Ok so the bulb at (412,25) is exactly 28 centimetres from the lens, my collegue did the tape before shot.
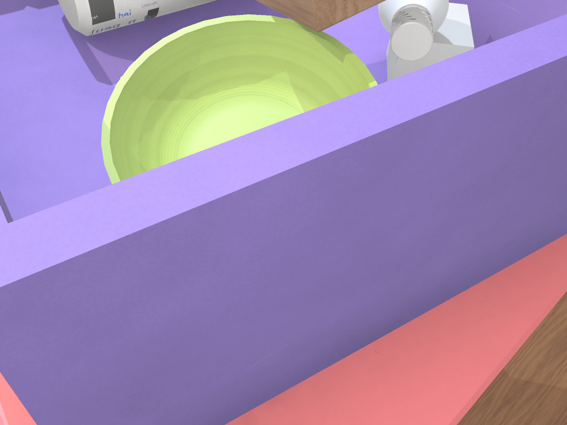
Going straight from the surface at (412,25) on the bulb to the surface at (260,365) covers 16 centimetres.
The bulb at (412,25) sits 28 centimetres from the camera.
